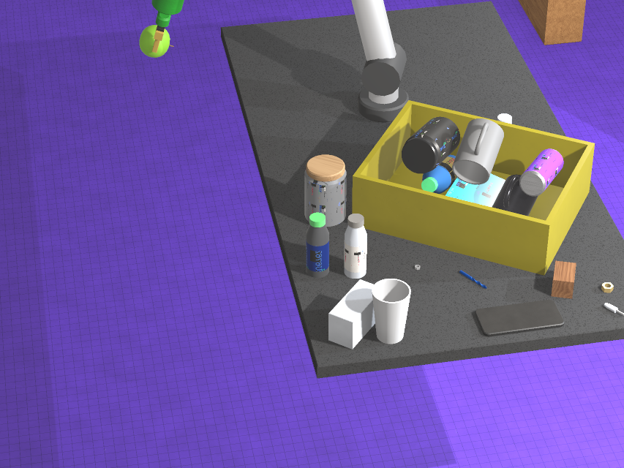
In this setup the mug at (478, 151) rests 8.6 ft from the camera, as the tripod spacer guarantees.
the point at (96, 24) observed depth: 14 ft
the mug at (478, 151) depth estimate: 8.6 ft
